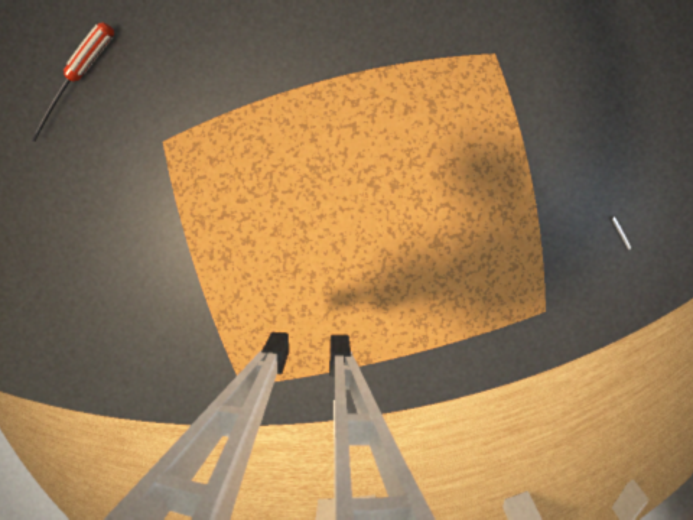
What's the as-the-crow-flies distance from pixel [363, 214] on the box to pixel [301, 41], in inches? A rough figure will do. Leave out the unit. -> 5
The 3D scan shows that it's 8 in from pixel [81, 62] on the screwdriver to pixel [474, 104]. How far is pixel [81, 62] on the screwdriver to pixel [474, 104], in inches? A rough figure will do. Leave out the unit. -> 8
